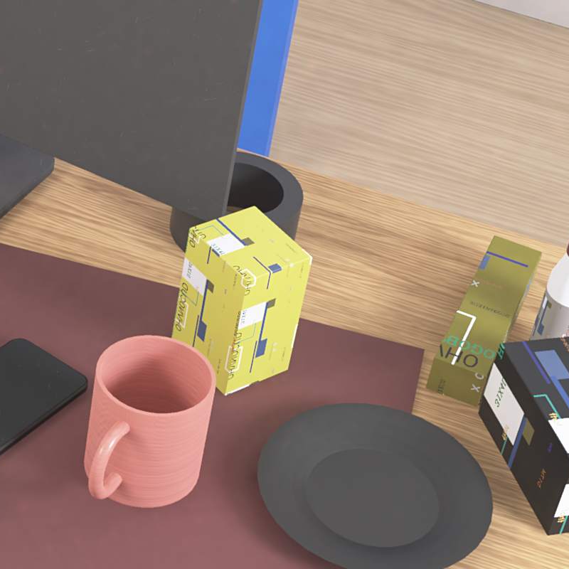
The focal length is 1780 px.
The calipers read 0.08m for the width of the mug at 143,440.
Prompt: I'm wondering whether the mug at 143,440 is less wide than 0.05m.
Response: No

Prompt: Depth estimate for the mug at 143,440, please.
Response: 1.19m.

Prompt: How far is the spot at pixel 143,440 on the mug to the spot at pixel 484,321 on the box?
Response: It comes to 0.34m.

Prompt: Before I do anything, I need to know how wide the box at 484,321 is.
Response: 0.05m

